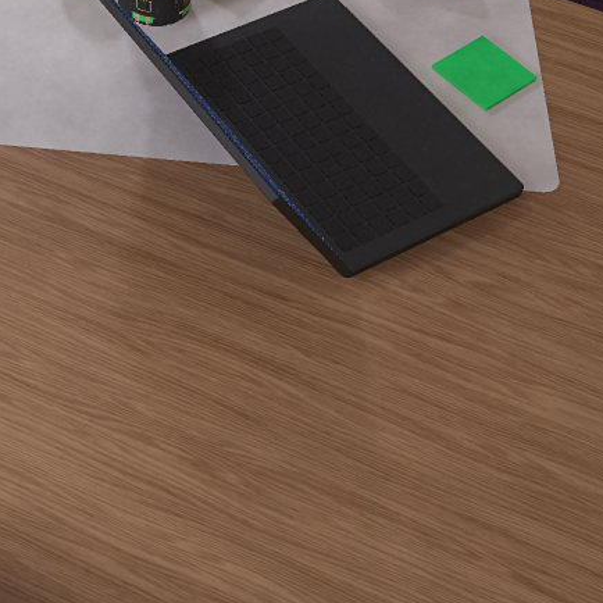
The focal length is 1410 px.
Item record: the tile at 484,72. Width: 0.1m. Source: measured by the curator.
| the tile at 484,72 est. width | 0.1m |
